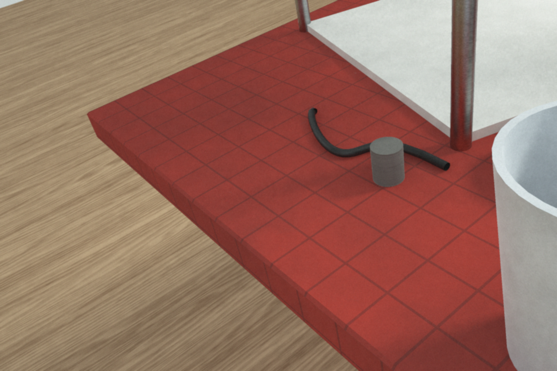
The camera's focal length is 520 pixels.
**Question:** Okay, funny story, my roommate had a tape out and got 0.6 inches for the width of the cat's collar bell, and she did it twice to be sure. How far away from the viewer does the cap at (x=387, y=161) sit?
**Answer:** 12.1 inches

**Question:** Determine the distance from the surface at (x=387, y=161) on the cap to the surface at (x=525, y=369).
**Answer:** 5.5 inches

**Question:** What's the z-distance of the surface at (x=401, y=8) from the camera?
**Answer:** 21.3 inches

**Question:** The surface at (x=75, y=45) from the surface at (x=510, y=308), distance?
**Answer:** 117.5 inches

